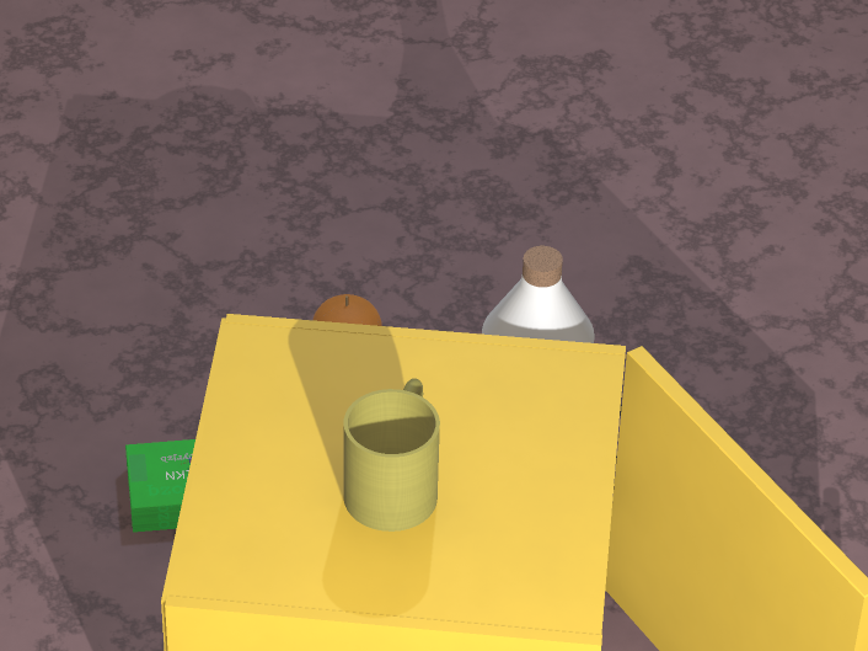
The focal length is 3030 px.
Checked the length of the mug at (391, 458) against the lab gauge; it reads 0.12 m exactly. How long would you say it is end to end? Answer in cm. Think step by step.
Real span = 12.0 cm (your figure)
No estimate is needed, so the answer is 12.0 cm.
